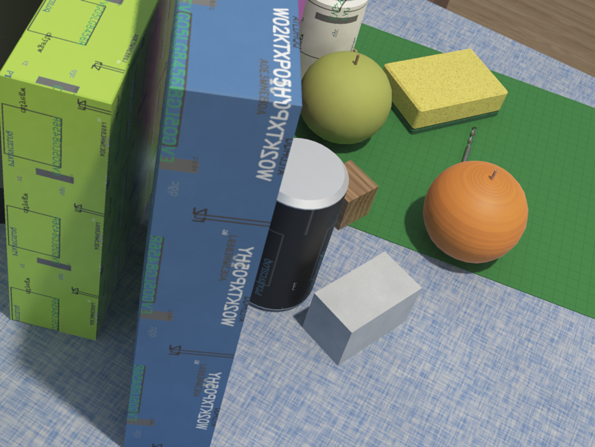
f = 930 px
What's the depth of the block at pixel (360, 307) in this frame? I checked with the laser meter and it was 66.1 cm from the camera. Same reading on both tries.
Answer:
66.1 cm
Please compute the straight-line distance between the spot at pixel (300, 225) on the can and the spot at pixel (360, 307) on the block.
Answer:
8.3 cm
